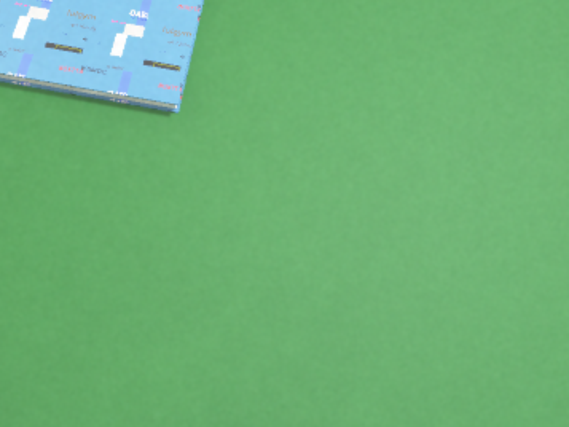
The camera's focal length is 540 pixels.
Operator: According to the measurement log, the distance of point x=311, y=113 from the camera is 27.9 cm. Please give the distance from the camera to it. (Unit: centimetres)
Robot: From what you told me, 27.9 cm.
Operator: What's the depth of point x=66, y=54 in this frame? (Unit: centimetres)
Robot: It's 25.9 cm away.
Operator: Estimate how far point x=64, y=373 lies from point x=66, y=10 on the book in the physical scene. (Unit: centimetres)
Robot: Straight line: 18.1 cm.
